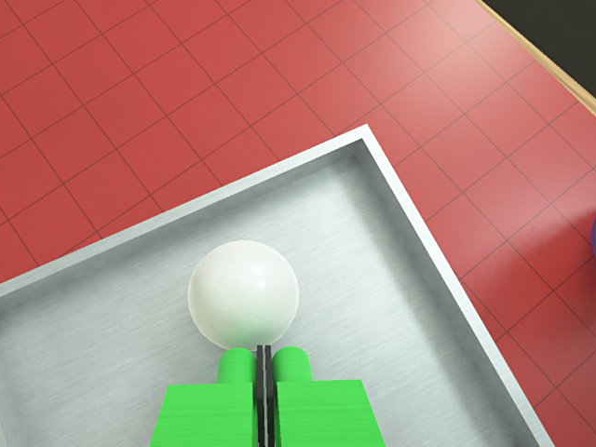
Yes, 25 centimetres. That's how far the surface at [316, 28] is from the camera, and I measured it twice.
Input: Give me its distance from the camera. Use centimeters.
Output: 25
